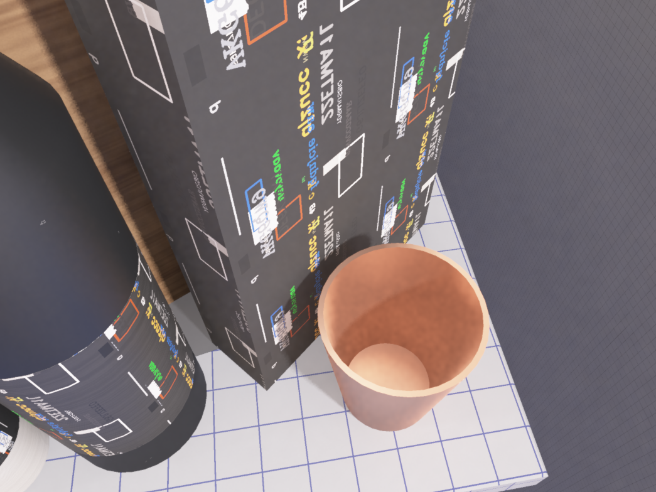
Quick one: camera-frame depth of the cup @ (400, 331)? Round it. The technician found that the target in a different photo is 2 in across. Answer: 14 in.
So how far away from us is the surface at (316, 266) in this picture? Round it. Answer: 12 in.
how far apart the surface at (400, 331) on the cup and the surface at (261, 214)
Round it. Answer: 7 in.
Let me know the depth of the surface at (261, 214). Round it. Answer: 9 in.
